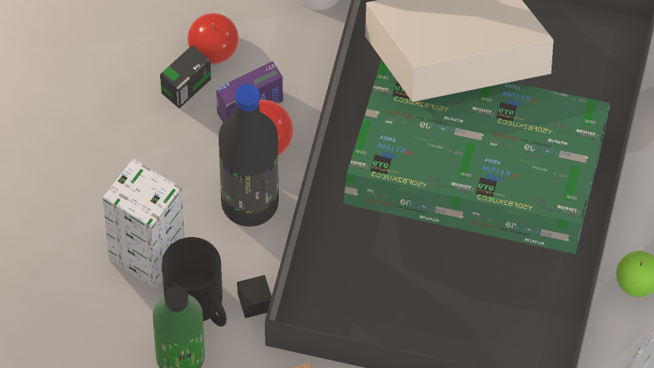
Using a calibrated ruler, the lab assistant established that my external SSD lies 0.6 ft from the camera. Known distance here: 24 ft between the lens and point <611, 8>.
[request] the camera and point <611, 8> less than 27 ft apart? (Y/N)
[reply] Y
